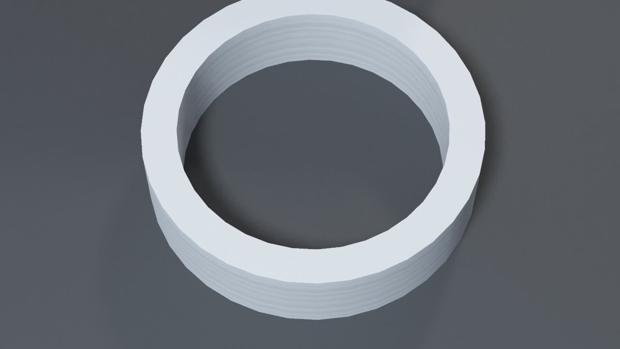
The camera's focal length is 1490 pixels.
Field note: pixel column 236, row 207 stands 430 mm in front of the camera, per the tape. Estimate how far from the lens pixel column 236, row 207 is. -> Depth: 430 mm.
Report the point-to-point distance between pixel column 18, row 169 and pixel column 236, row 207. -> It comes to 65 mm.
